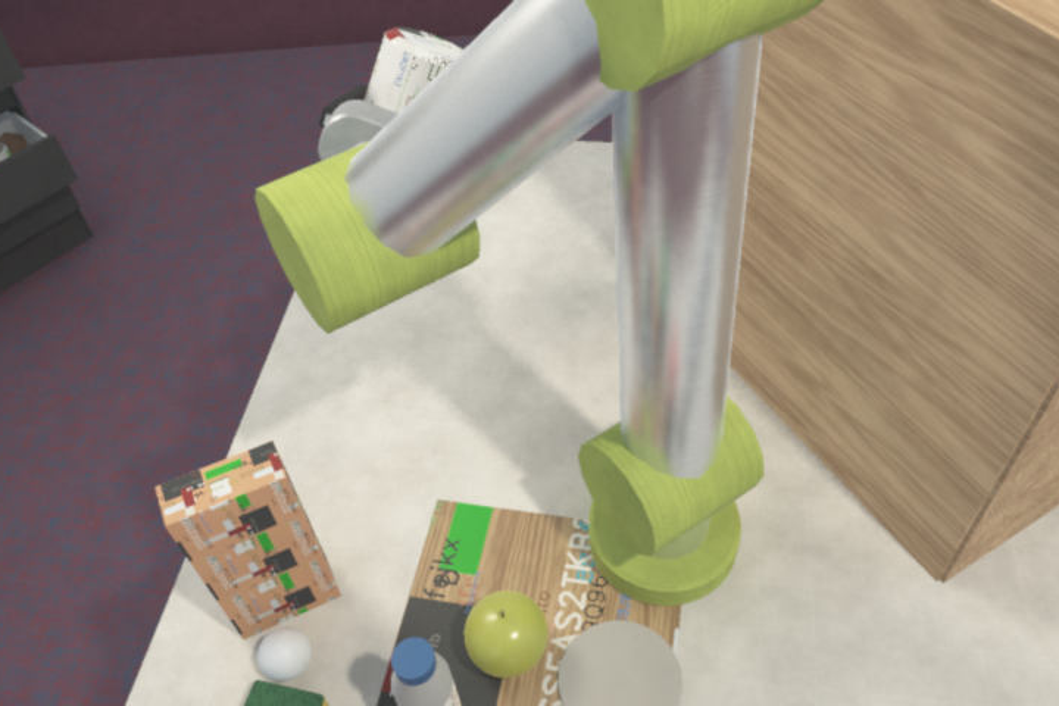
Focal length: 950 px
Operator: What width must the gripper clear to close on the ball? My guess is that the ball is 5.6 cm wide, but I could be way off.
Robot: 4.1 cm
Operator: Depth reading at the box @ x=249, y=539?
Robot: 72.1 cm
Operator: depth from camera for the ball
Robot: 76.3 cm
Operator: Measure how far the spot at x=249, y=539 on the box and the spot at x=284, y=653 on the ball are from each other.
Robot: 11 cm
